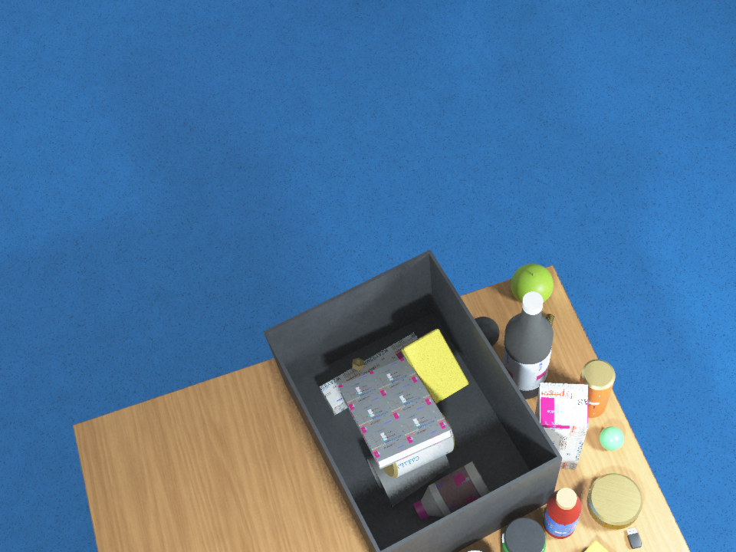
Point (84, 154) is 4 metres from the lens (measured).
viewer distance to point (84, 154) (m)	4
